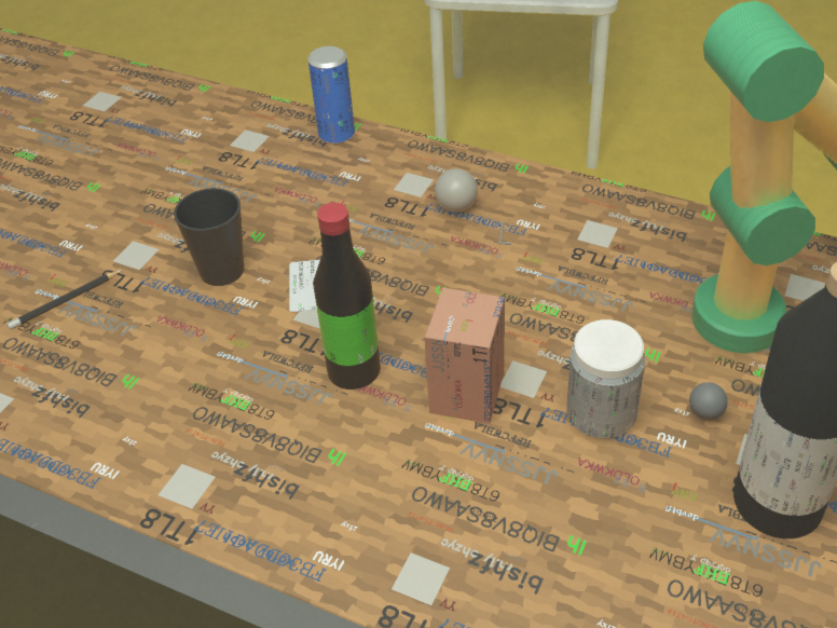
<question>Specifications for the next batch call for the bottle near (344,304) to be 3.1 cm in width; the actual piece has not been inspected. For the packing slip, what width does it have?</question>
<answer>5.9 cm</answer>
